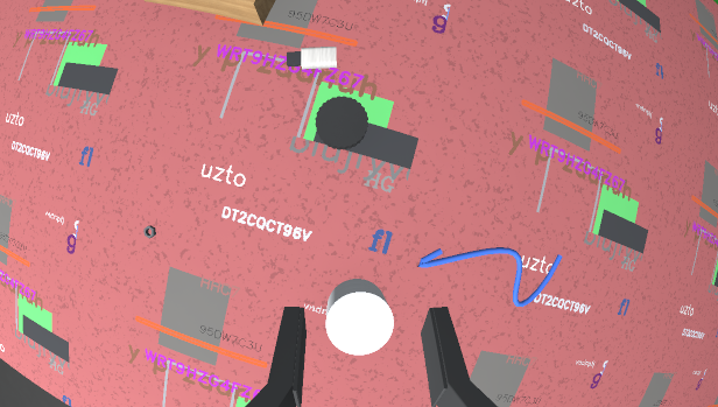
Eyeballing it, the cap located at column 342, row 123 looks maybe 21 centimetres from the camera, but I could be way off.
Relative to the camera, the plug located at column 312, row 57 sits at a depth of 26.7 centimetres.
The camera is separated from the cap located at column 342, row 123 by 26.4 centimetres.
